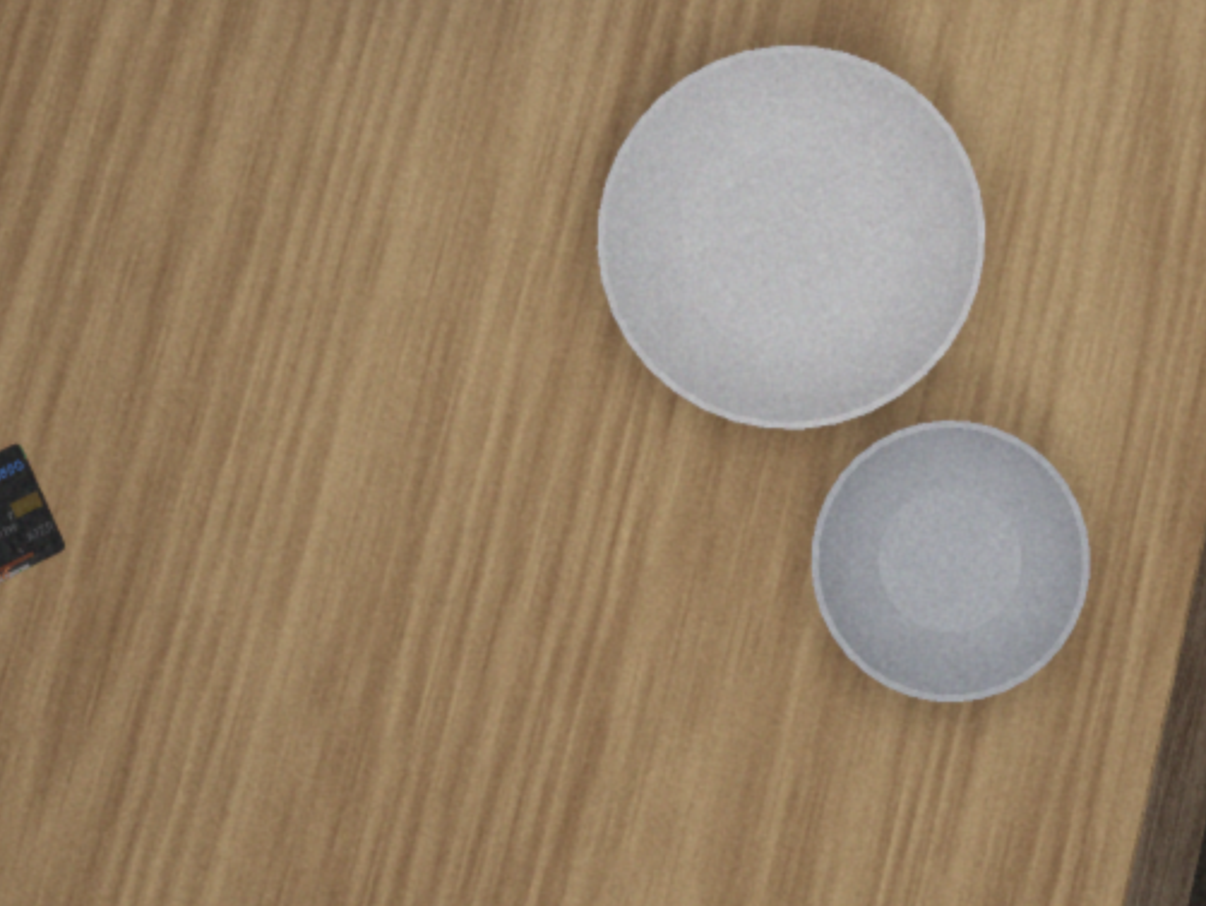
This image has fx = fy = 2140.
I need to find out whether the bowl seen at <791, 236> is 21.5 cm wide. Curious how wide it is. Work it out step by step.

Depth ≈ 94.6 cm
Opposite edges: (599, 236), (983, 236)
Span in pixels = 983 − 599 = 384 px
Real span = depth × span in pixels ÷ focal length = 94.6 × 384 ÷ 2140 = 17.0 cm
